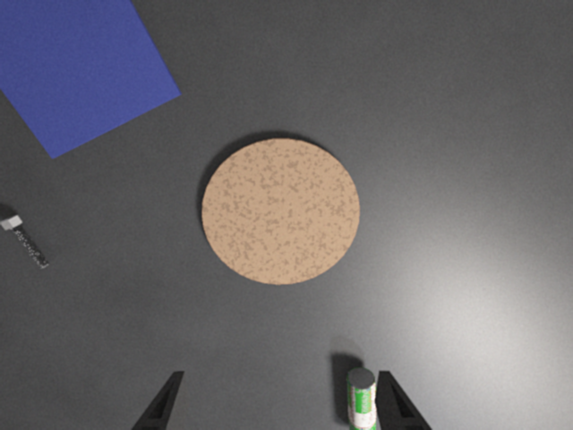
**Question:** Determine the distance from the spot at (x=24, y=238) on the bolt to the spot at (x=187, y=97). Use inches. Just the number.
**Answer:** 5.3

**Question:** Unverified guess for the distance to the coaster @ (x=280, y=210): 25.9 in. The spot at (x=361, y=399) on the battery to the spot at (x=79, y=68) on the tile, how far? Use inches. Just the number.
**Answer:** 11

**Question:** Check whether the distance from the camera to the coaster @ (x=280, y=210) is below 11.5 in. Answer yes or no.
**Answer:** Yes

